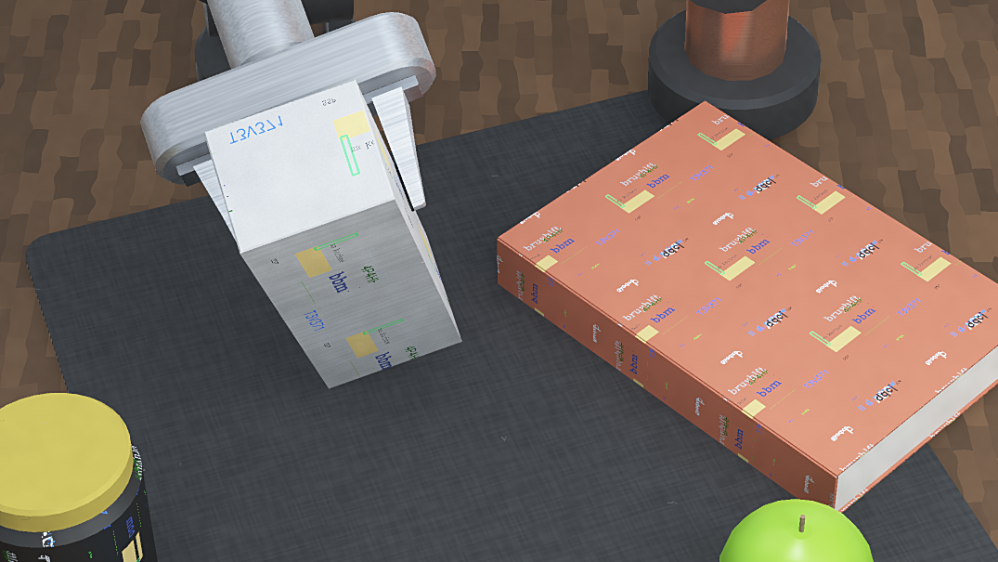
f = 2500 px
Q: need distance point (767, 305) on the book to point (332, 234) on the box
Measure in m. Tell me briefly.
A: Estimated: 0.294 metres.
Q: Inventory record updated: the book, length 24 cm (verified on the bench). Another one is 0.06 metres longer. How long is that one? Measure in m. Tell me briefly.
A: It works out to 0.3 metres.
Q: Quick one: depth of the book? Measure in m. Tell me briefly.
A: The depth is 1.297 metres.
